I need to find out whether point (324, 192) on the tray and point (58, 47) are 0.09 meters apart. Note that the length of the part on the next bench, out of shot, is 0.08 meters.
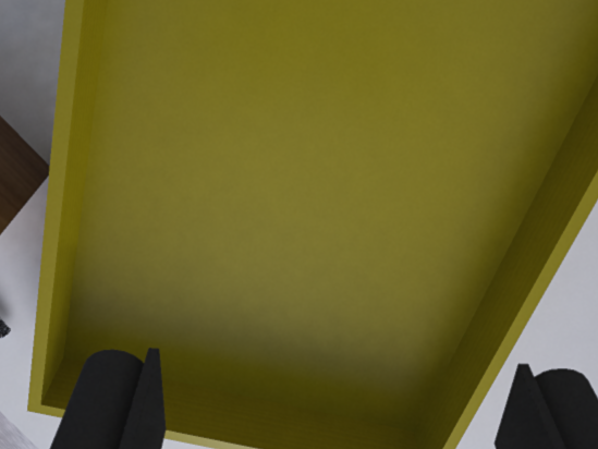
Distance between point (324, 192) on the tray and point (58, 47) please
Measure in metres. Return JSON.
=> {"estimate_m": 0.1}
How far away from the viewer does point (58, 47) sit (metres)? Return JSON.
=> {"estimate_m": 0.21}
